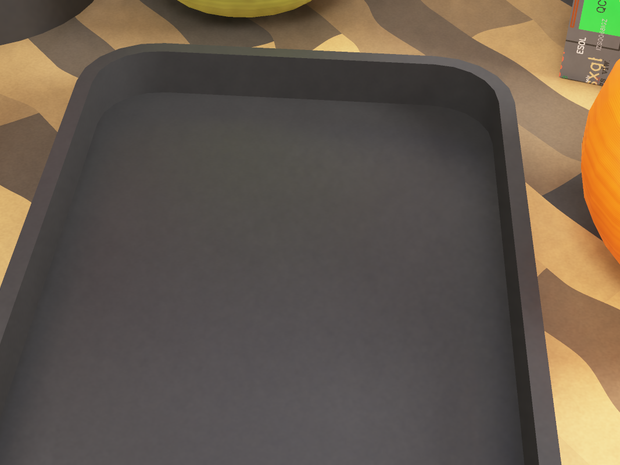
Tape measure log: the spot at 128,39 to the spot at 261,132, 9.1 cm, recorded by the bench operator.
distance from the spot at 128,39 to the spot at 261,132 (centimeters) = 9.1
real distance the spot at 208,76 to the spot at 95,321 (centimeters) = 12.7
